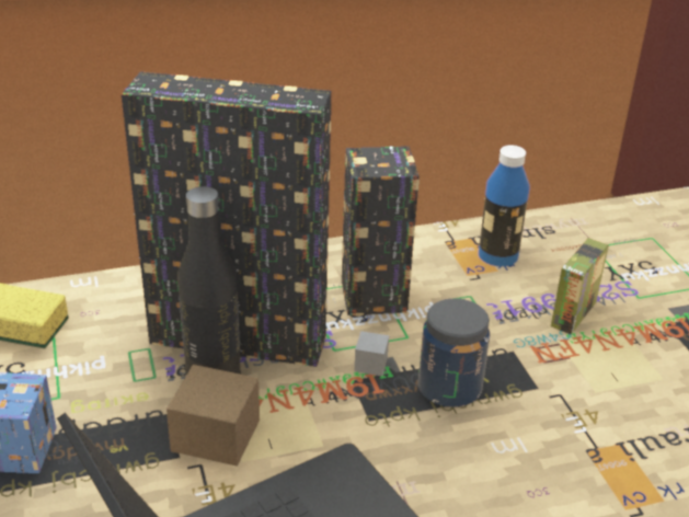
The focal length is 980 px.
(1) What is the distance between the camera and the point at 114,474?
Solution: around 780 mm
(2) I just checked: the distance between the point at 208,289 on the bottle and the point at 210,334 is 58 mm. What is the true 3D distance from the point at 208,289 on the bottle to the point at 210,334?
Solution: 58 mm
